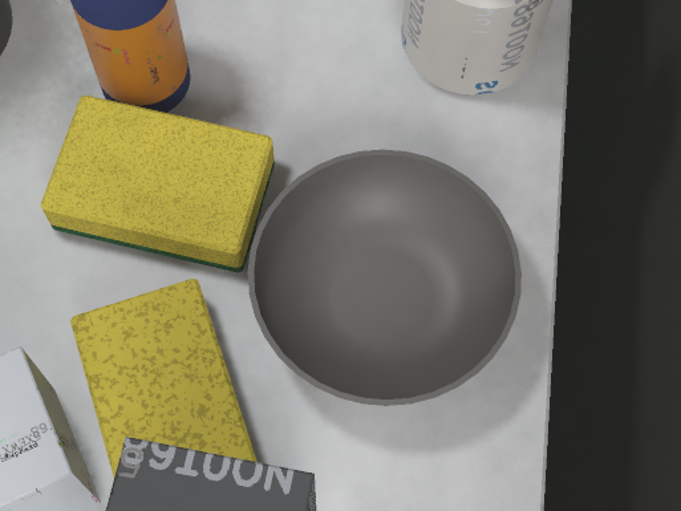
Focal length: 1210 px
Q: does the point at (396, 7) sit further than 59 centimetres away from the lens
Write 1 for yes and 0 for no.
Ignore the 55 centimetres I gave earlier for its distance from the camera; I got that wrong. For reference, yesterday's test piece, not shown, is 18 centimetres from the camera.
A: 1.
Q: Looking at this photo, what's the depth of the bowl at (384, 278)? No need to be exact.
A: Close to 63 centimetres.
